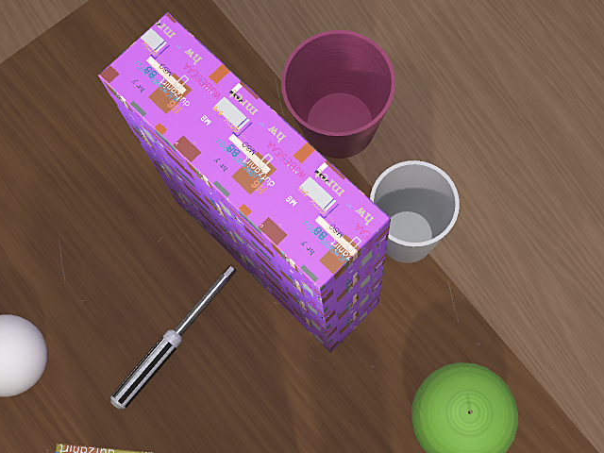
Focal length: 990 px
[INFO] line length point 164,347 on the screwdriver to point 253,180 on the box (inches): 11.3
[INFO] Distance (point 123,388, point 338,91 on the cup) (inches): 12.5
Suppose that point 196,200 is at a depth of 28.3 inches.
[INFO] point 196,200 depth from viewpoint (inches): 28.3
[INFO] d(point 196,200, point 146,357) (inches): 6.7
